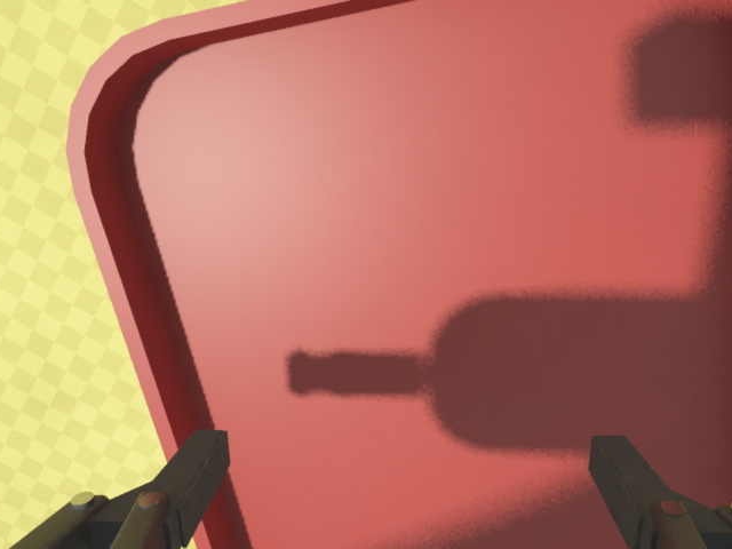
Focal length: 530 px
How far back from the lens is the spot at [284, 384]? 7.8 inches
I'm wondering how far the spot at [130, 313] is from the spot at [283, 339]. 2 inches
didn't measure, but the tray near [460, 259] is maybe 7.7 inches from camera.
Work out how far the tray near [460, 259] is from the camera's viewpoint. 7.1 inches
